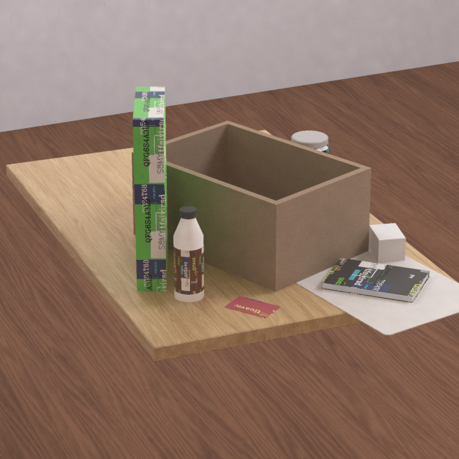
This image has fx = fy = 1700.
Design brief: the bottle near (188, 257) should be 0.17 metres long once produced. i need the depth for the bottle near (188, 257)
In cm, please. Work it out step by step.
Real size ≈ 17.5 cm
Edges: (188, 206), (188, 301)
Apparent size = 301 - 206 = 95 px
Depth = focal length * real size / apparent size = 1700 * 17.5 / 95 = 313.2 cm
